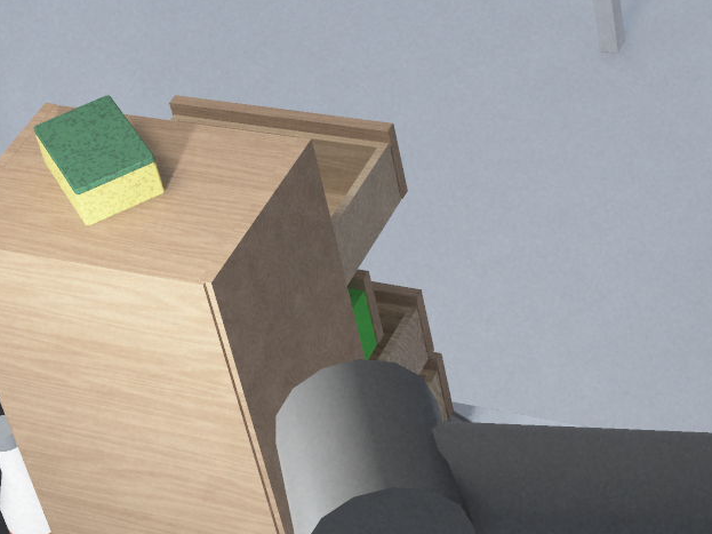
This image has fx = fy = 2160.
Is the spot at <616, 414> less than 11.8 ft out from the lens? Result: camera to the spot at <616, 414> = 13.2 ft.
No

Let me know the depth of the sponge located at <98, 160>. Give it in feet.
Depth: 6.6 ft.

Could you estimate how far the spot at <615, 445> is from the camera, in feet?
5.2 ft.

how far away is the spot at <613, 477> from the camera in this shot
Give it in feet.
The camera is 5.1 ft from the spot at <613, 477>.

